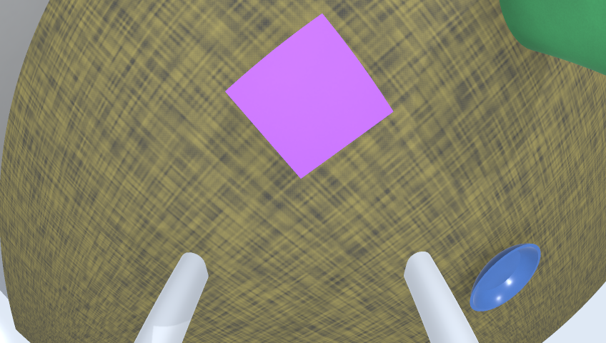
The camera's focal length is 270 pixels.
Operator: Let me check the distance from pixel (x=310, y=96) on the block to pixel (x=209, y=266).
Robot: About 13.5 centimeters
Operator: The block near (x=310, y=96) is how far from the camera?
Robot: About 8.3 centimeters
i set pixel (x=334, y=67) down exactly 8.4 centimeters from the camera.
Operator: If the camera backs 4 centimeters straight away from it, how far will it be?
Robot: 12.4 centimeters
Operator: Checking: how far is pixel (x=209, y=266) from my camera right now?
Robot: About 17.3 centimeters
